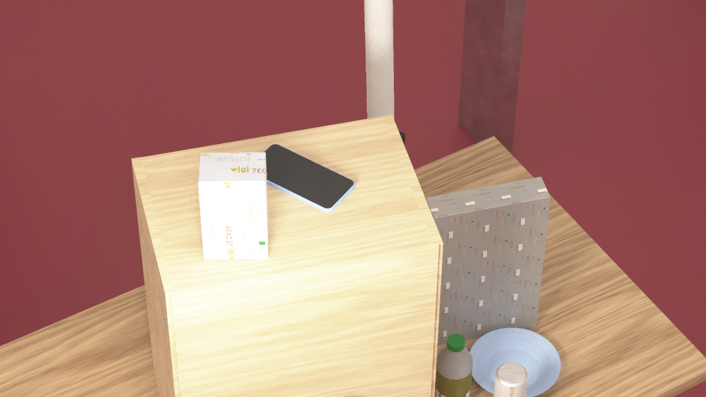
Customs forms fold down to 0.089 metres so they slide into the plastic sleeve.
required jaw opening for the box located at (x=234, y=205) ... 0.1 metres
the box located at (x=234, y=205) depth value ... 2.74 metres
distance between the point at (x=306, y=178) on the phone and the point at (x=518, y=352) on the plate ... 0.64 metres
